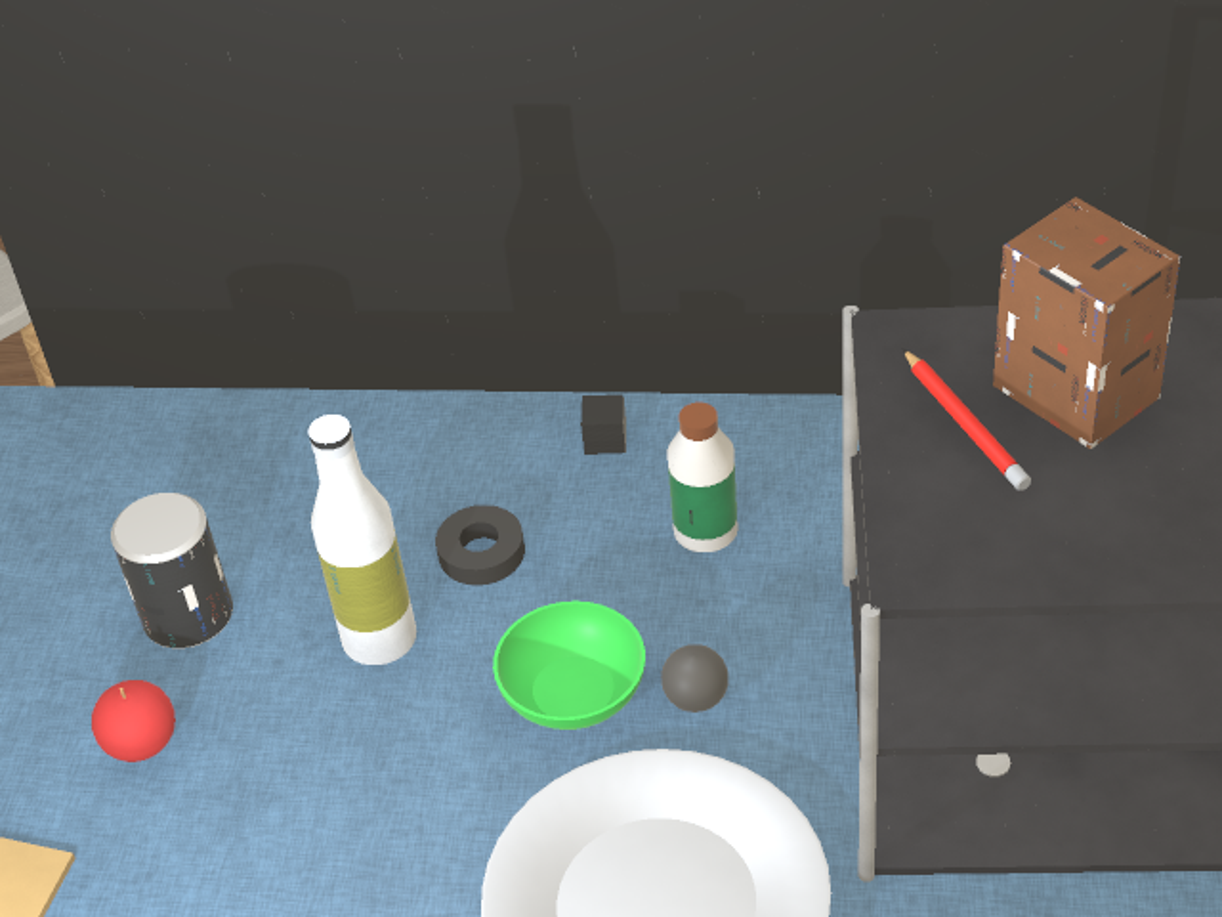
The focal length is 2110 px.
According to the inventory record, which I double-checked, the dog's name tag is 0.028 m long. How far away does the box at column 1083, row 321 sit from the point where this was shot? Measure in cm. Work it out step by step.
True span: about 10.6 cm
Opposite edges: (999, 310), (1167, 335)
Span in the image = sqrt((1167 - 999)^2 + (335 - 310)^2) = 170 px
Distance from the camera = focal length * true span / span in the image = 2110 * 10.6 / 170 = 131.6 cm
